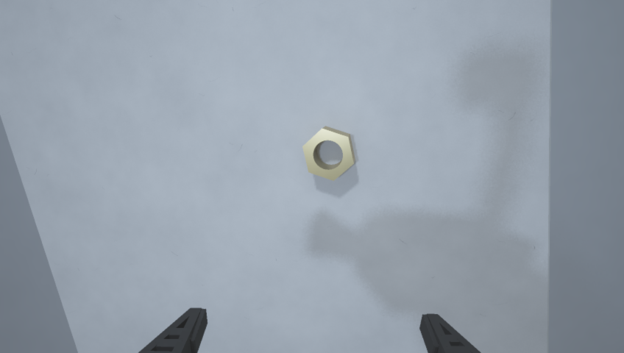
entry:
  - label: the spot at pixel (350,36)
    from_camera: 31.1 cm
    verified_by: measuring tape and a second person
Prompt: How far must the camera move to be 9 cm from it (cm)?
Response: That comes to 22.1 cm.

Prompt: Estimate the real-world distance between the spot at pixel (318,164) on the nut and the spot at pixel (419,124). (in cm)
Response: It comes to 9.8 cm.

